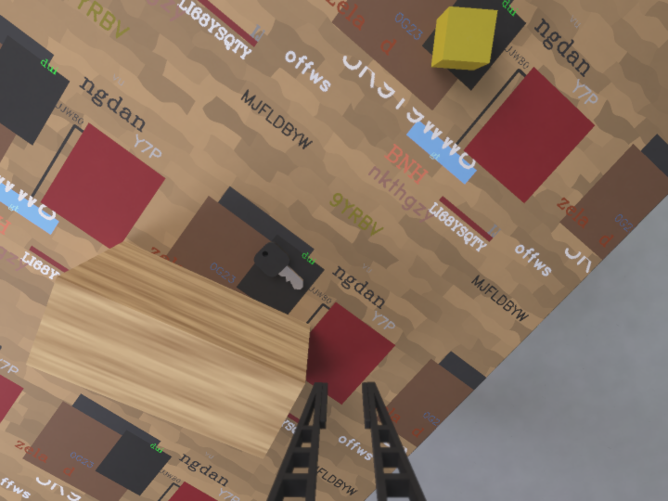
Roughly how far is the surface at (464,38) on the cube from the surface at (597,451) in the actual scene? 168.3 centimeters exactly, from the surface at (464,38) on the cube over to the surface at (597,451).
168.3 centimeters
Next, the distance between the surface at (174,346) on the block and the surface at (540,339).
133.4 centimeters
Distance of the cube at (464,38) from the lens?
29.2 centimeters
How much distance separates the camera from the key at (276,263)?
36.4 centimeters
